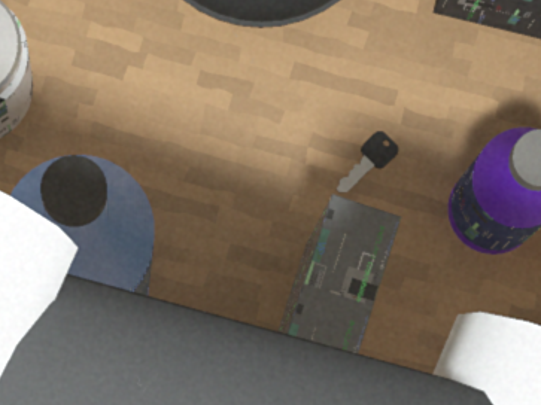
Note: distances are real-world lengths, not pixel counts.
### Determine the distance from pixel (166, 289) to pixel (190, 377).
As the crow flies, pixel (166, 289) to pixel (190, 377) is 68.3 cm.

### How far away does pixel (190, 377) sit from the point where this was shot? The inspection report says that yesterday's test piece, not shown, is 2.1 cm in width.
Pixel (190, 377) is at a depth of 64.3 cm.

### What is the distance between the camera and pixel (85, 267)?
The distance from the camera to pixel (85, 267) is 110.4 cm.

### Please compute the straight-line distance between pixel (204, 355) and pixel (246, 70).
The distance from pixel (204, 355) to pixel (246, 70) is 71 cm.

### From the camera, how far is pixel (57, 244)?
The z-distance from the camera to pixel (57, 244) is 61.5 cm.

